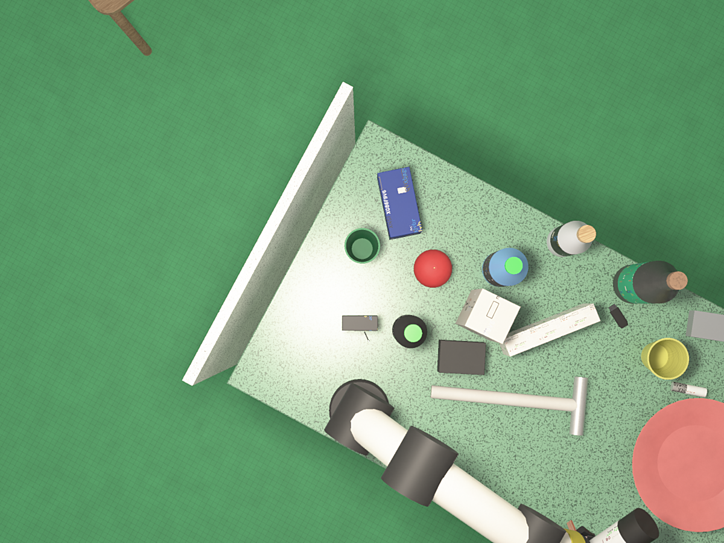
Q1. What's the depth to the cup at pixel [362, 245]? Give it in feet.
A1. Around 6.8 feet

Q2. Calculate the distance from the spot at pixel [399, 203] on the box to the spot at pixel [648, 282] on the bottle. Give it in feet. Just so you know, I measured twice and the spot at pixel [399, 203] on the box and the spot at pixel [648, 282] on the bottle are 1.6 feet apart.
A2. 1.6 feet

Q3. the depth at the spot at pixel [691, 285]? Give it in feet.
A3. Around 10.1 feet

